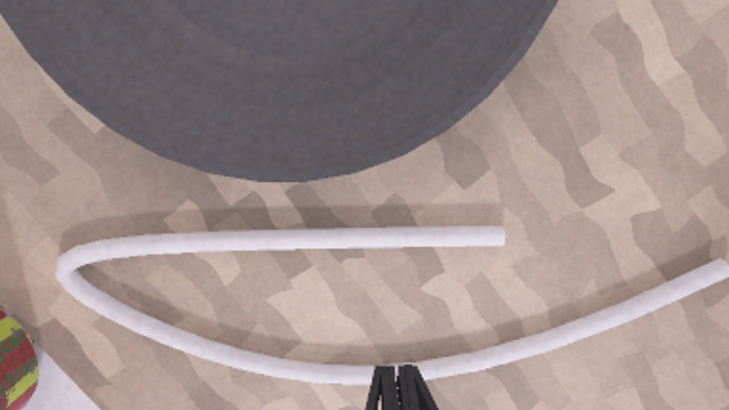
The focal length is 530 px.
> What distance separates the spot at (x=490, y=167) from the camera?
It's about 180 millimetres away.
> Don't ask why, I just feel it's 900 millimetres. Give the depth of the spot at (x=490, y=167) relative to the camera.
Its depth is about 180 millimetres.
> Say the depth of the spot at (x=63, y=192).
The camera is 182 millimetres from the spot at (x=63, y=192).
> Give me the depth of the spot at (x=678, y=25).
About 170 millimetres.
